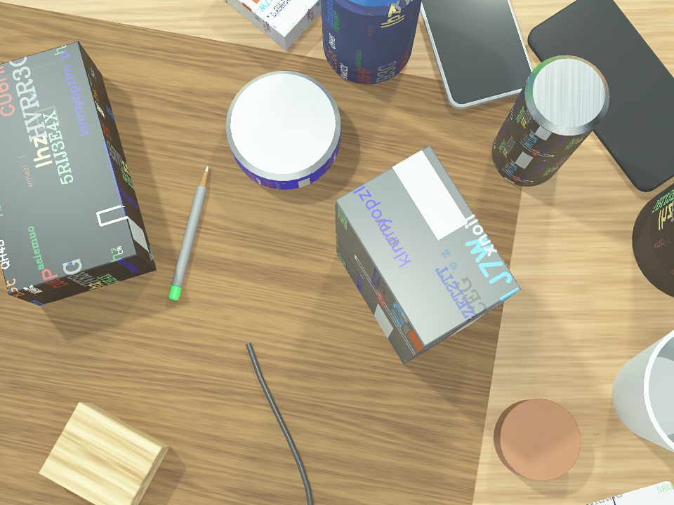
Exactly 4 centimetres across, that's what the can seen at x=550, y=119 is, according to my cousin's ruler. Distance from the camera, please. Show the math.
Real span = 4.0 cm (given)
Edge pixels: (517, 98), (579, 144)
Apparent span = √((579 - 517)² + (144 - 98)²) = 77 px
Focal length ≈ 890 px
Distance from the camera = focal length · real span / apparent span = 890 · 4.0 / 77 = 46.2 cm
